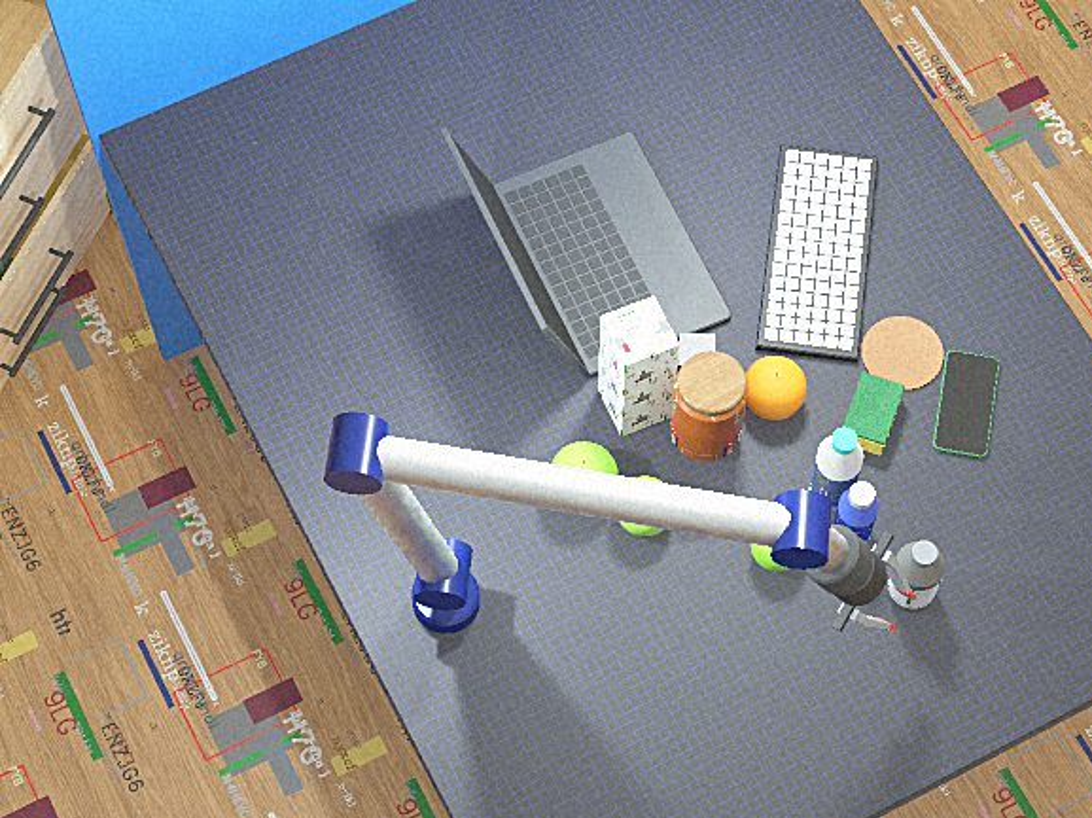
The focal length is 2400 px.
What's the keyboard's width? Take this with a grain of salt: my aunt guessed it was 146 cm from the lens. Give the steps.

Depth ≈ 309.7 cm
Opposite edges: (769, 247), (867, 259)
Span in pixels = √((867 - 769)² + (259 - 247)²) = 99 px
Real span = depth × span in pixels / focal length = 309.7 × 99 / 2400 = 12.8 cm
